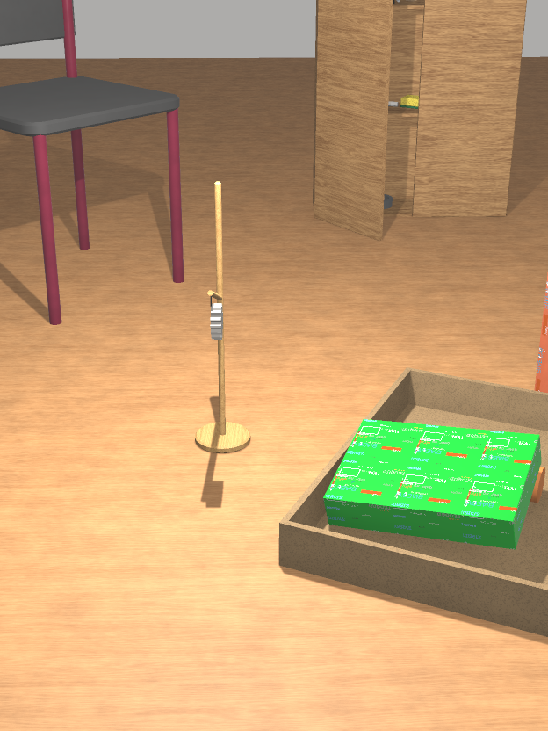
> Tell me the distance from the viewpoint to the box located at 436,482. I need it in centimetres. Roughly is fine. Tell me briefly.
I'd say 166 cm.
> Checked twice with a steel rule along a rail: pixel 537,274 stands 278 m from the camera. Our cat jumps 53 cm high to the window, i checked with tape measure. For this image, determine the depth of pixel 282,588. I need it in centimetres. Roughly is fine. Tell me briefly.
157 cm.
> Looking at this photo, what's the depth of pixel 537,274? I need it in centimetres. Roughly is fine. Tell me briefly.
I think there's been a mix-up: it looks like 278 cm, not 278 m.
